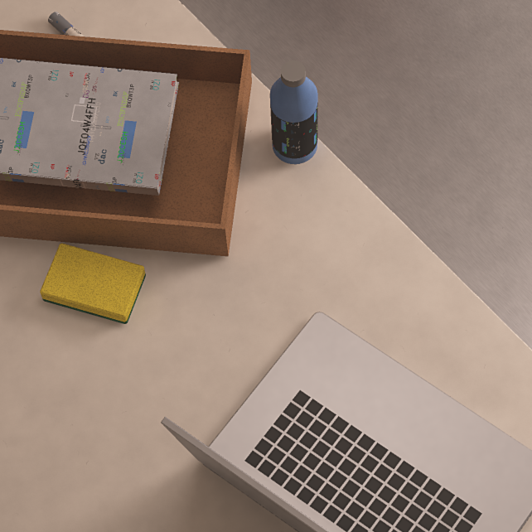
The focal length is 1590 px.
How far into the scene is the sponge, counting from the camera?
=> About 1.97 m.
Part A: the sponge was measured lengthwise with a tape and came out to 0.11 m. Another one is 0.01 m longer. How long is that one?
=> 0.12 m.
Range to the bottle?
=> About 1.86 m.
